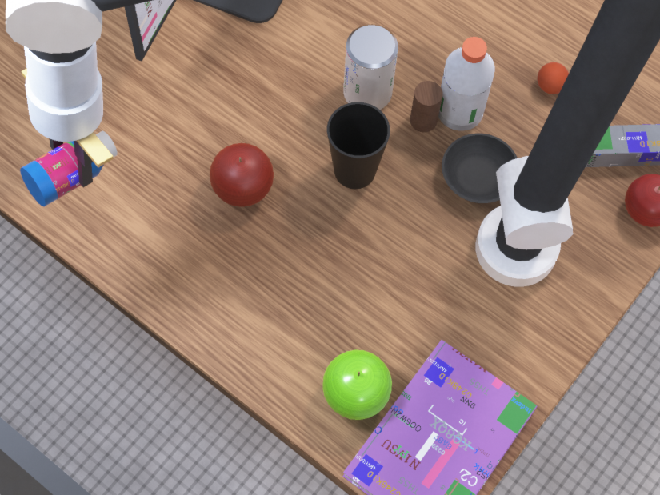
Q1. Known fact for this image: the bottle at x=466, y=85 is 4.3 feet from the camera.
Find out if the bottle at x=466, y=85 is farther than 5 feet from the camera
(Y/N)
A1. N

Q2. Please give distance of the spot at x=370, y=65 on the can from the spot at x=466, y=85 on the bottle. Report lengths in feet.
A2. 0.3 feet

